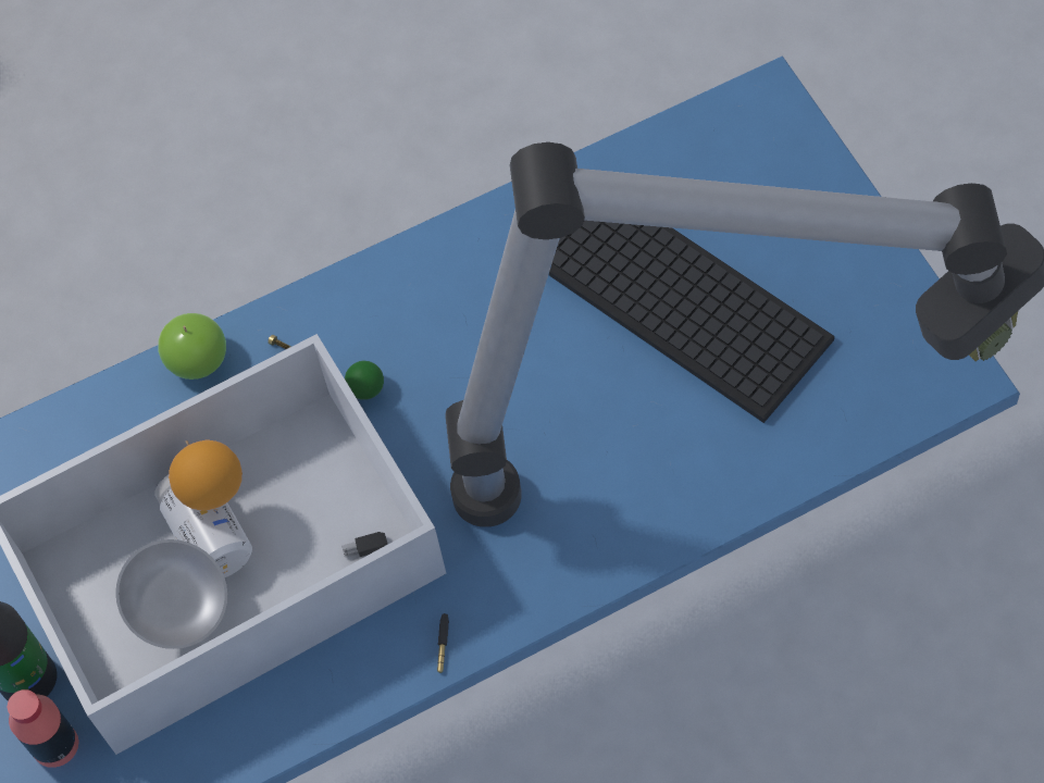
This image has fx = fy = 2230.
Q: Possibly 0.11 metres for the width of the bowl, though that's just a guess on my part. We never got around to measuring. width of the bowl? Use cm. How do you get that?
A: Distance from the camera ≈ 226.1 cm
Endpoints: (132, 554), (210, 633)
Size in pixels = √((210 − 132)² + (633 − 554)²) = 111 px
Real size = distance from the camera × size in pixels ÷ focal length = 226.1 × 111 ÷ 2230 = 11.3 cm
